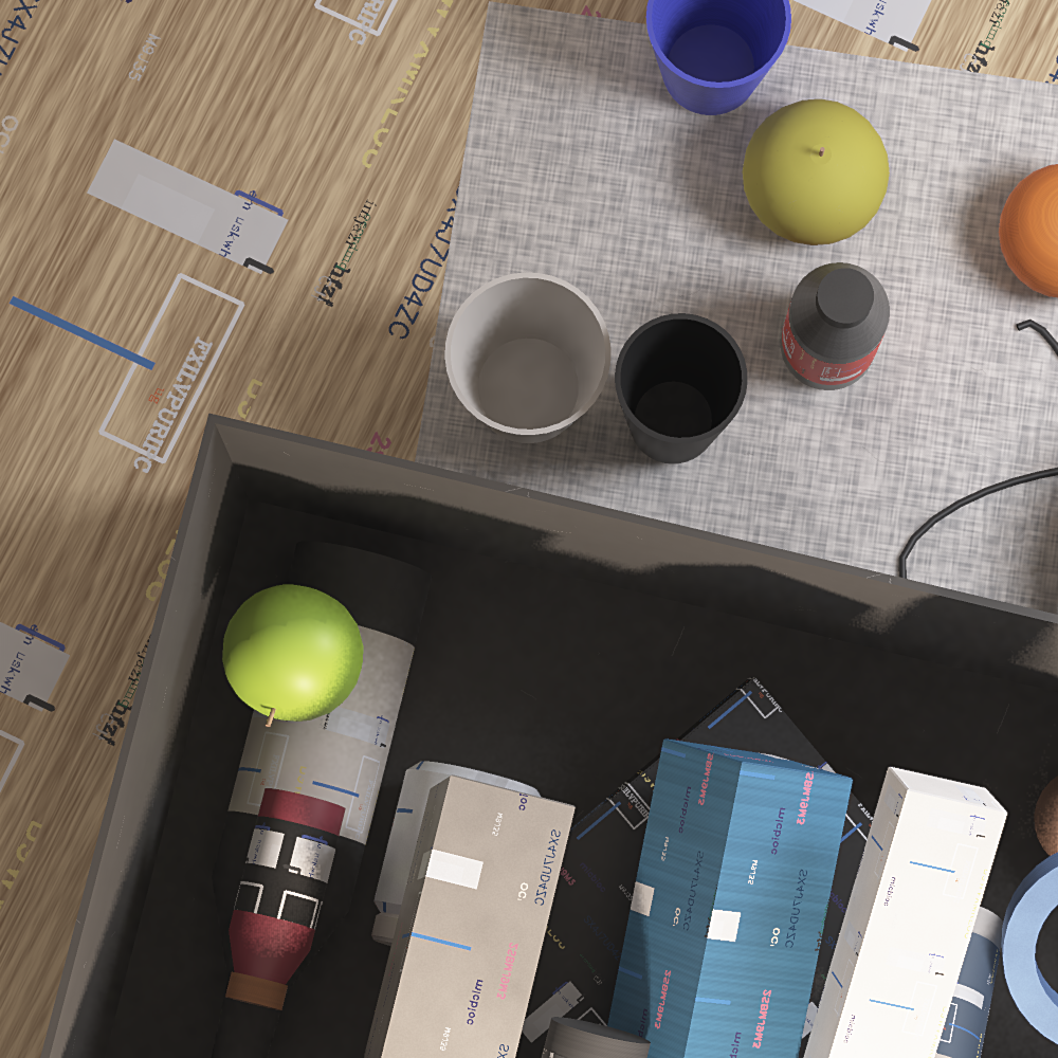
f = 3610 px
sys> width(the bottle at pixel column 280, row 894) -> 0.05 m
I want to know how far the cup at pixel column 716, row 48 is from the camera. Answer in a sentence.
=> The cup at pixel column 716, row 48 sits 2.41 m from the camera.
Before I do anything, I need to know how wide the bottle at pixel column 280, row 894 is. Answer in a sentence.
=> The bottle at pixel column 280, row 894 has a width of 0.05 m.
